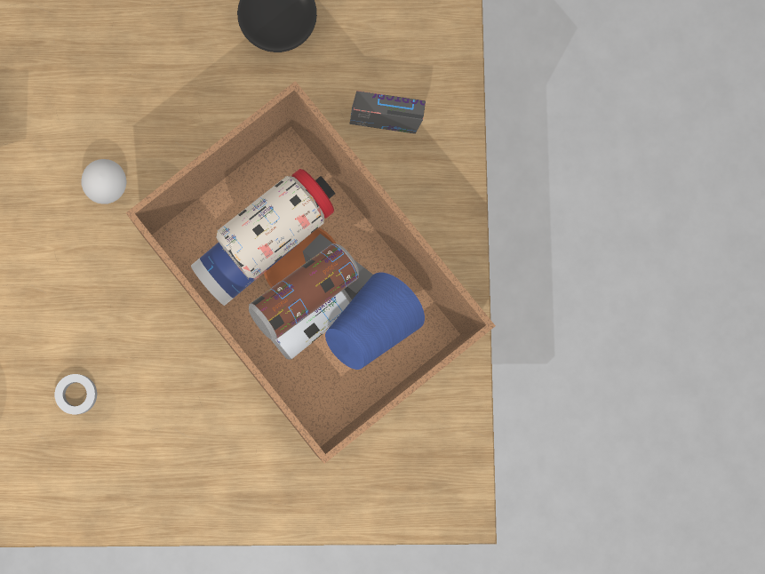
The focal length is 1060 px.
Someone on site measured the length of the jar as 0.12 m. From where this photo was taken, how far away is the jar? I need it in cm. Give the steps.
True size = 12.0 cm (as stated)
Edges: (231, 258), (320, 187)
Size in pixels = sqrt((320 - 231)**2 + (258 - 187)**2) = 114 px
Distance = focal length * true size / size in pixels = 1060 * 12.0 / 114 = 111.6 cm
